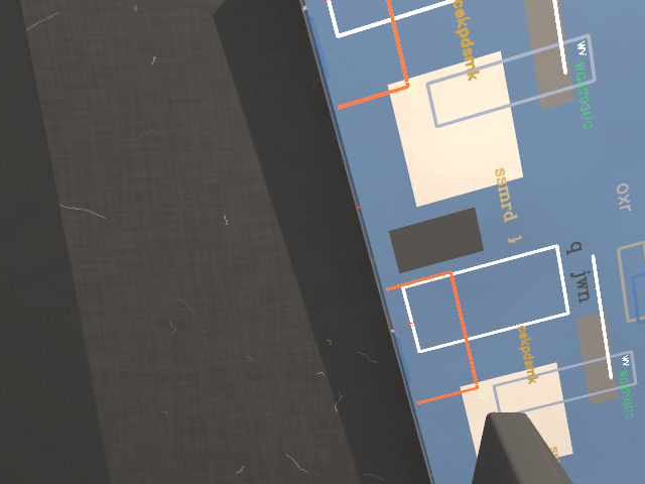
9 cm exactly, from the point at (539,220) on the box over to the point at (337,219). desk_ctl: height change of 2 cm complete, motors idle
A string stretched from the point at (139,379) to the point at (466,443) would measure 17 cm.
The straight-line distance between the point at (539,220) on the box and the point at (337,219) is 9 cm.
